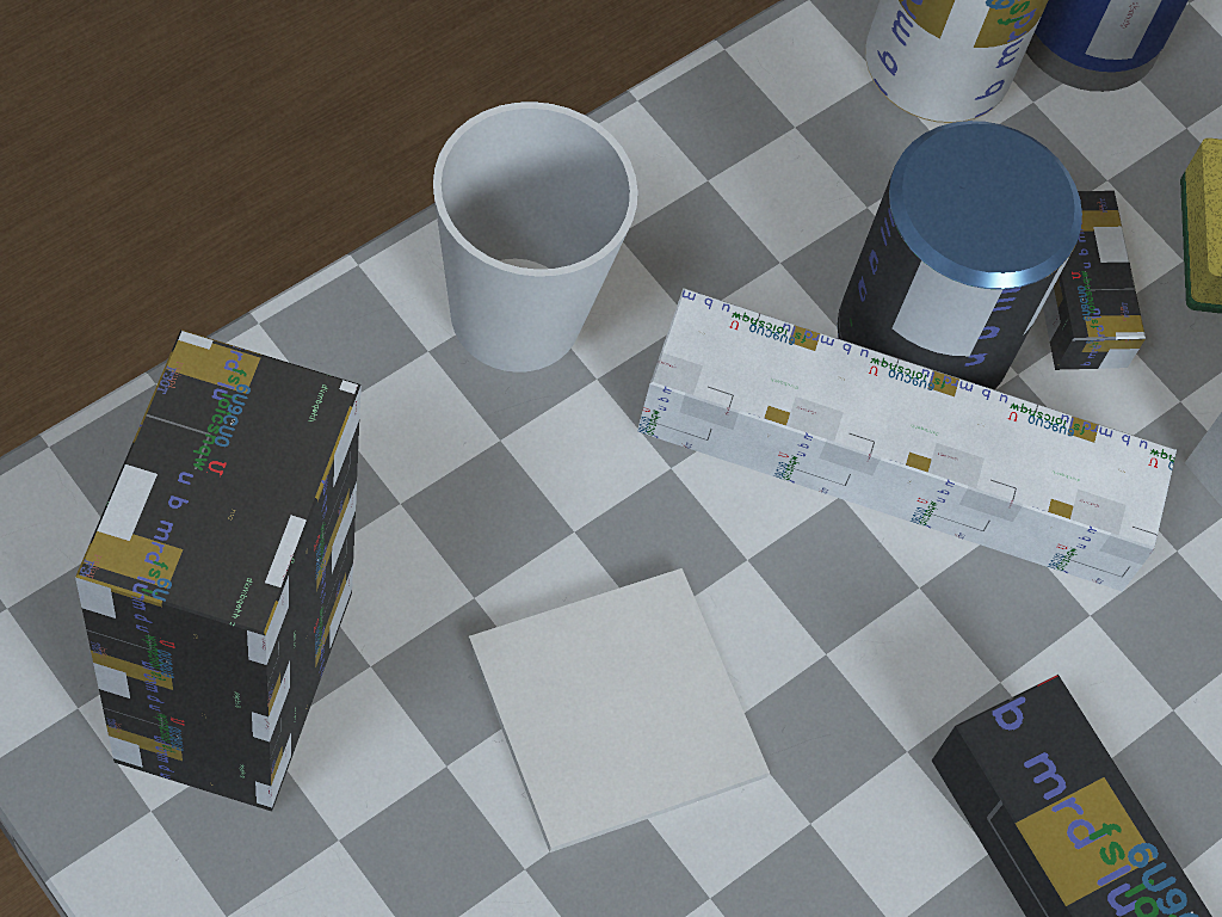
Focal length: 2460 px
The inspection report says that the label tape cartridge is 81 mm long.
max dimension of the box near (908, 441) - 203 mm
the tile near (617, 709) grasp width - 88 mm
